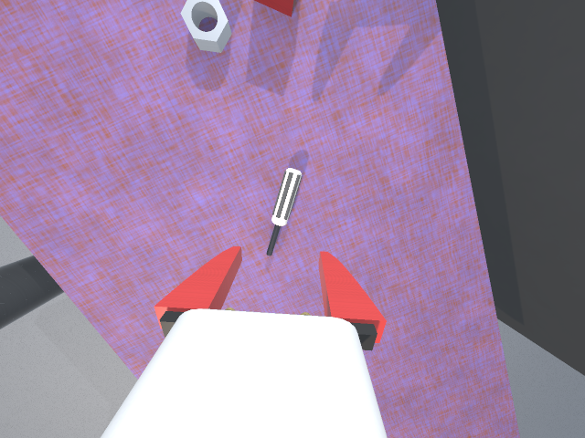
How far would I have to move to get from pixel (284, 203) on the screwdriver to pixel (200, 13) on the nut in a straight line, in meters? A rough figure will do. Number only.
0.21

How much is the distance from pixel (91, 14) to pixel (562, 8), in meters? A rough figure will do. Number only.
0.64

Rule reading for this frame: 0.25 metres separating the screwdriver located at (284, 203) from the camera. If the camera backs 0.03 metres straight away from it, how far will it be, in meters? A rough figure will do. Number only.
0.28

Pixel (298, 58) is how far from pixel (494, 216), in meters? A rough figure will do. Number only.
0.67

